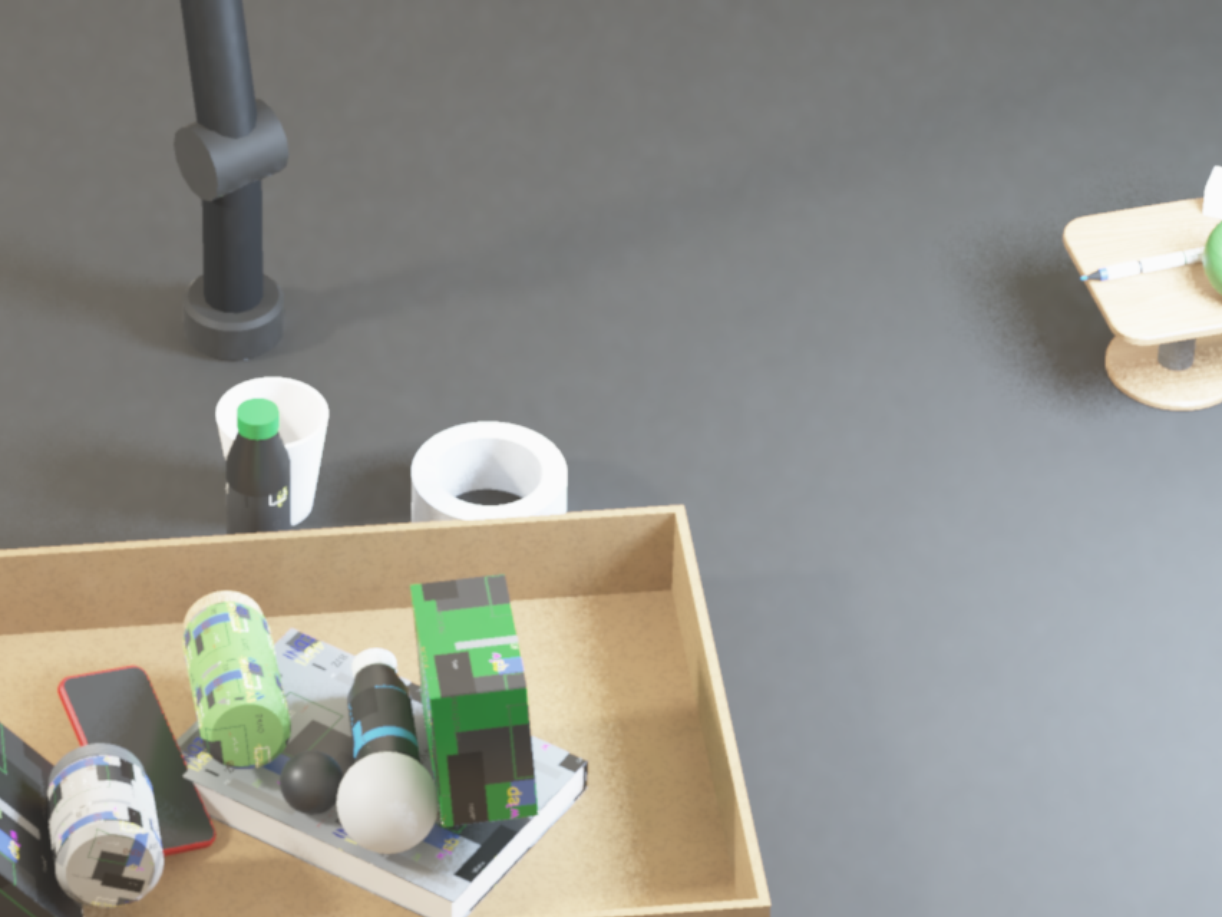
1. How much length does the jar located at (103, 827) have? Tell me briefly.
It comes to about 0.11 m.
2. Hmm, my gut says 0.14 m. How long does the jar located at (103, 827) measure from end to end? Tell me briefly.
0.11 m, roughly.
